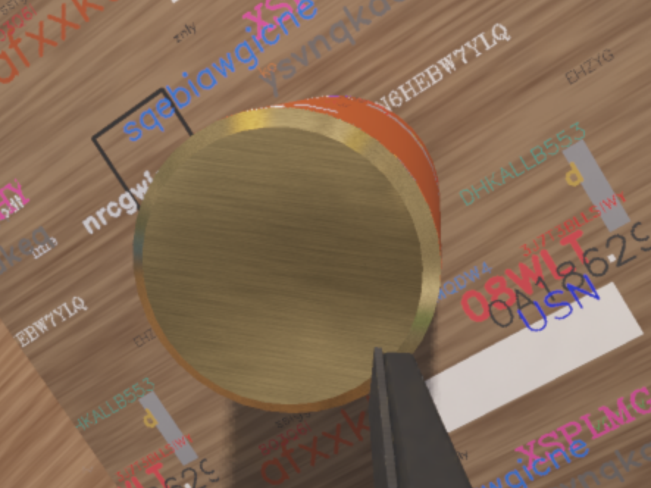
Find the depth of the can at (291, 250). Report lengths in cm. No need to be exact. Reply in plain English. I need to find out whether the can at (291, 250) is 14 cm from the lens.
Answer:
Close to 18 cm.
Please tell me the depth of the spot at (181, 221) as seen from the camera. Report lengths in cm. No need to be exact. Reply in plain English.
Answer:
Its depth is about 18 cm.
